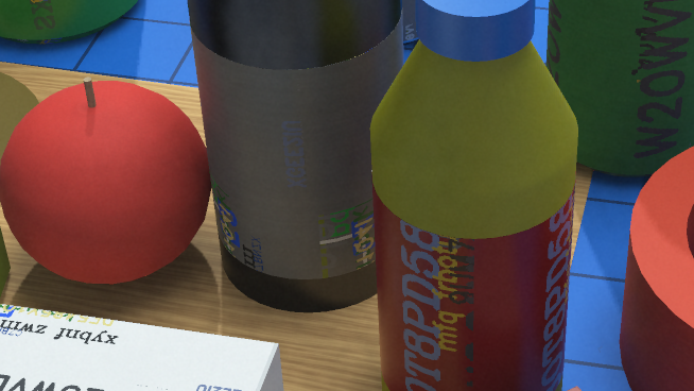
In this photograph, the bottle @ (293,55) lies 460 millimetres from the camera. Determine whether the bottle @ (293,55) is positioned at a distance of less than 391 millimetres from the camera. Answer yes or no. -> no
